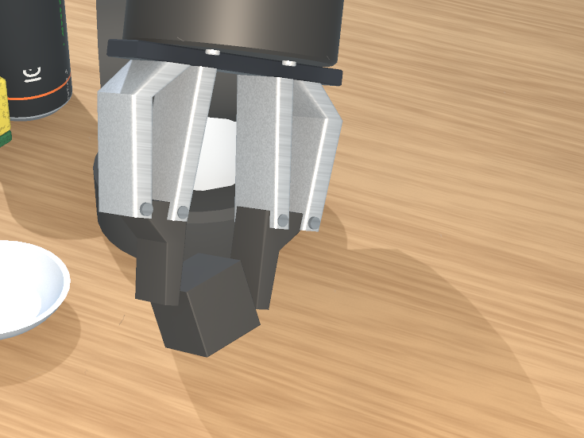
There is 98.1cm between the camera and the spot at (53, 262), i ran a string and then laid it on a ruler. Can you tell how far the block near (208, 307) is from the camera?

70cm.

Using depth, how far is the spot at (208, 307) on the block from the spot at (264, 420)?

21.4cm.

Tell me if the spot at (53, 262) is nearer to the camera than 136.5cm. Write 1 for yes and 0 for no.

1

